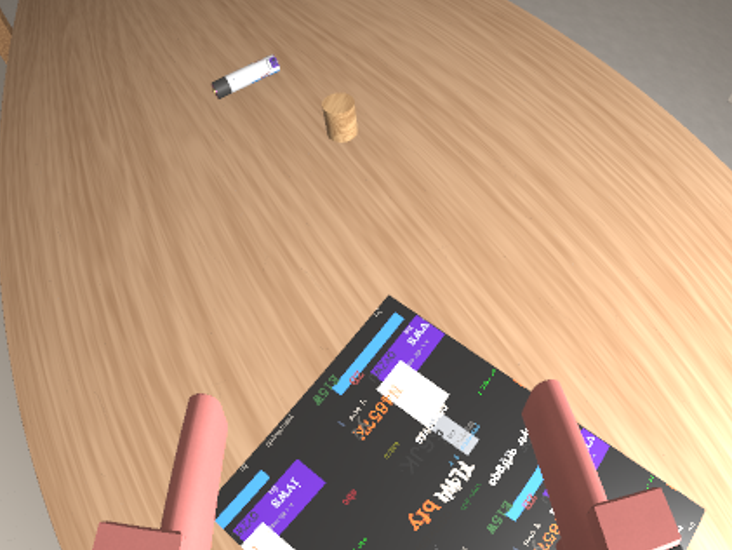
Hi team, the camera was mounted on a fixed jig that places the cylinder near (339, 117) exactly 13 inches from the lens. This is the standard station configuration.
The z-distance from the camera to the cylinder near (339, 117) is 13 inches.
